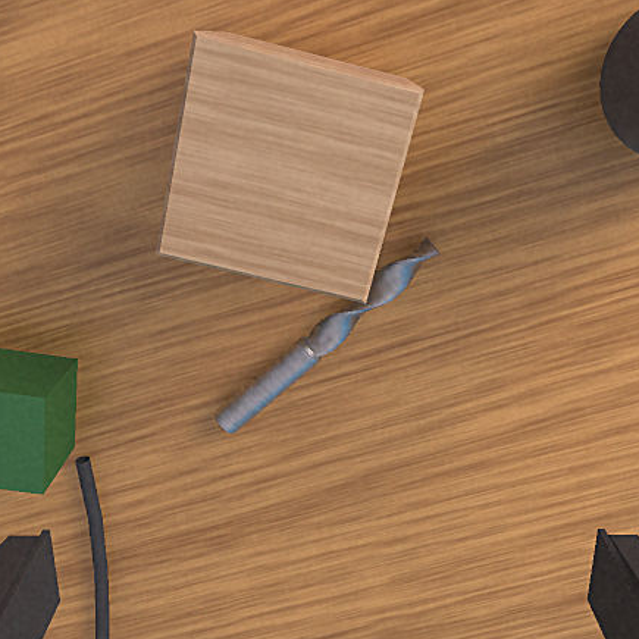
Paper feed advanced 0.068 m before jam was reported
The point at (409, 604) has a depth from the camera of 0.226 m.
